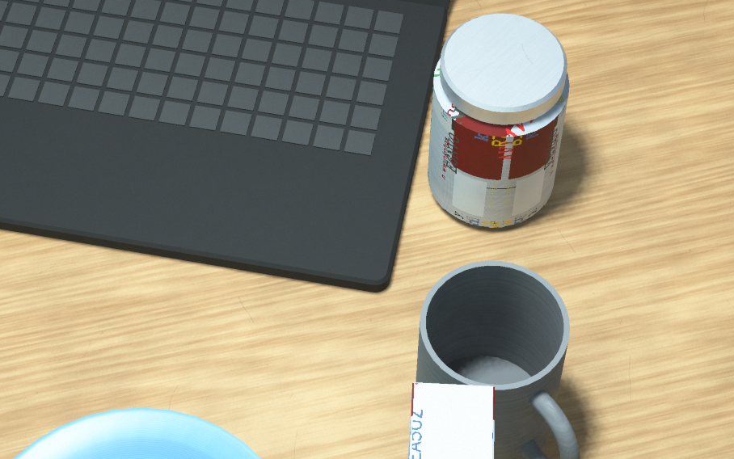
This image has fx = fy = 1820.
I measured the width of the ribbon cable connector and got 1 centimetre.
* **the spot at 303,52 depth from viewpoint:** 112 centimetres
